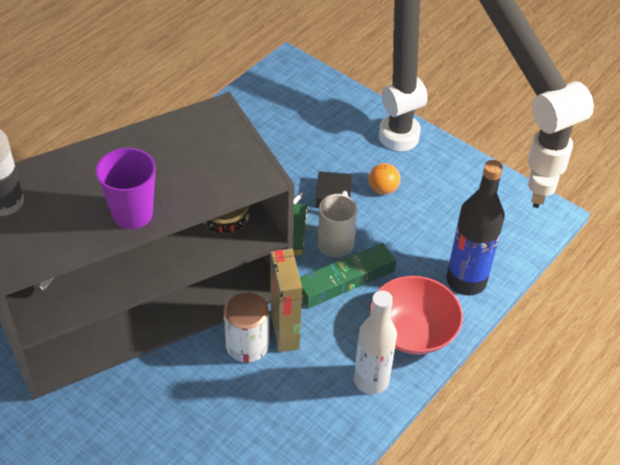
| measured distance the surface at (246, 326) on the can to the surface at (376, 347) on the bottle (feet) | 0.7 |
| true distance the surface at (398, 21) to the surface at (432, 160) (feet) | 1 |
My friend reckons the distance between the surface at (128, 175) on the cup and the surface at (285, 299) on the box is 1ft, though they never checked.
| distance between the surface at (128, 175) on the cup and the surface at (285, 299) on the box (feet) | 1.1 |
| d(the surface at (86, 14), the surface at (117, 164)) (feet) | 7.8 |
